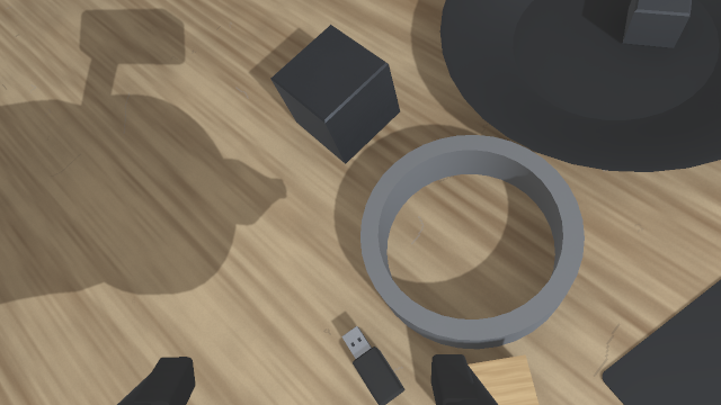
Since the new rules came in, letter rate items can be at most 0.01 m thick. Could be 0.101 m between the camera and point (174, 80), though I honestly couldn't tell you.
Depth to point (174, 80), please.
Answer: In camera coordinates, point (174, 80) has a depth of 0.316 m.
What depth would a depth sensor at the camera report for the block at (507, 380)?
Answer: The block at (507, 380) has a depth from the camera of 0.181 m.
